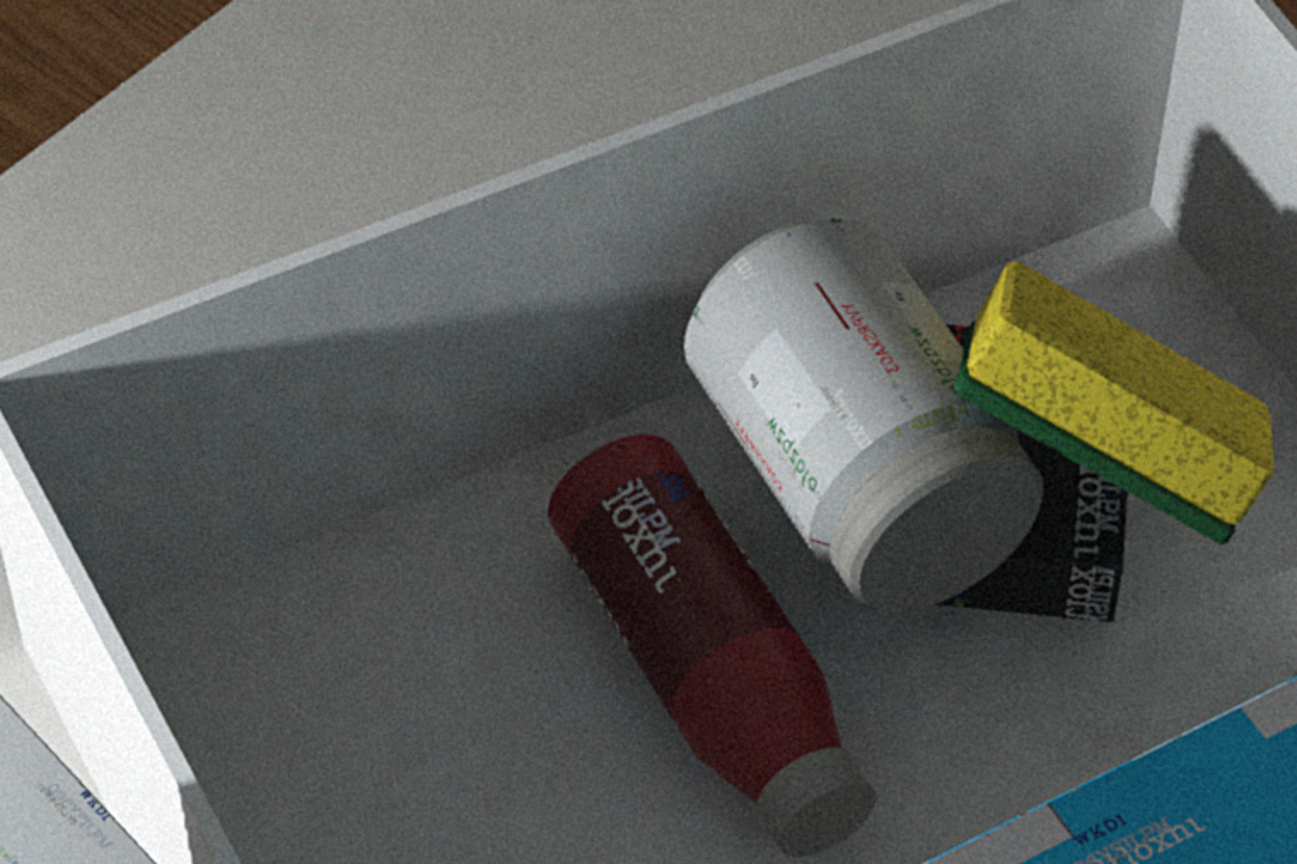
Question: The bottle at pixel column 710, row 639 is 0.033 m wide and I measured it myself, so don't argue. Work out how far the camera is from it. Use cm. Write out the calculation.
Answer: Actual size = 3.3 cm (as stated)
Endpoints: (653, 688), (779, 606)
Size in the image = sqrt((779 - 653)^2 + (688 - 606)^2) = 150 px
Focal length ≈ 3700 px
Distance from the camera = focal length * actual size / size in the image = 3700 * 3.3 / 150 = 81.4 cm
